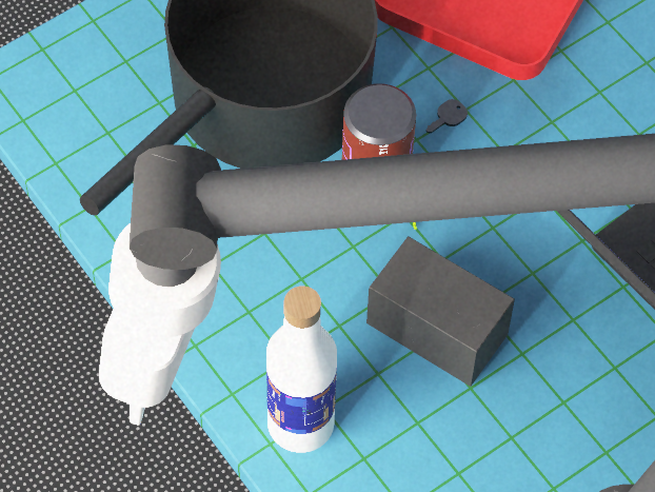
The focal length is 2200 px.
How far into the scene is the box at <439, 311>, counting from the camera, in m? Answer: About 1.96 meters
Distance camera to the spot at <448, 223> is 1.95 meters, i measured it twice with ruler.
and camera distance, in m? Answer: 1.95 meters
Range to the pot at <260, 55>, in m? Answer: About 2.03 meters
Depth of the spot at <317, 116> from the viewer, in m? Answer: About 1.9 meters
